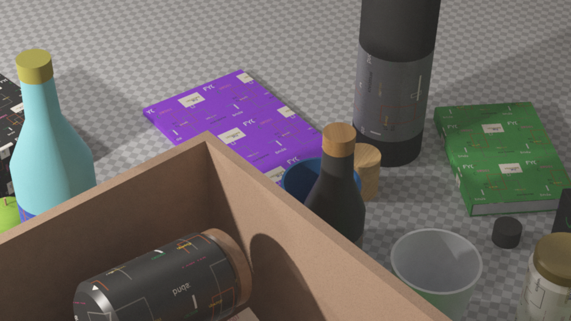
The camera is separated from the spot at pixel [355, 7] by 1.495 metres.
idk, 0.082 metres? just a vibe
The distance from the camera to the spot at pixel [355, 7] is 1.495 metres.
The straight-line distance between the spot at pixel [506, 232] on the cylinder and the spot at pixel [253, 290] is 0.316 metres.
